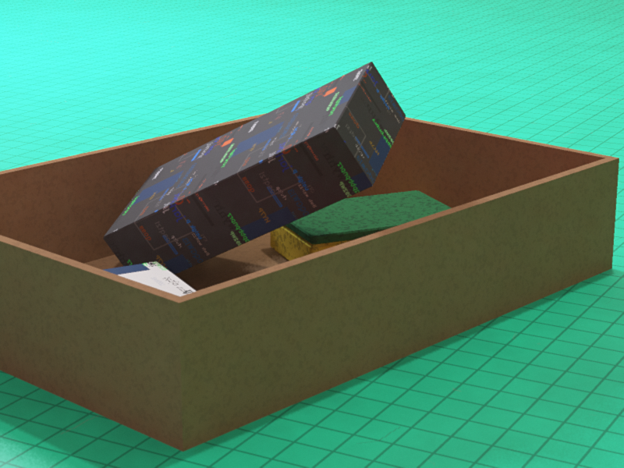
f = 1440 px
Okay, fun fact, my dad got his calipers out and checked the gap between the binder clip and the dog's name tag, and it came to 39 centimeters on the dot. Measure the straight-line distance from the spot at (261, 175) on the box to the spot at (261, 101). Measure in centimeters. 63.7
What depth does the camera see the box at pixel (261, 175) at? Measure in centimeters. 83.2
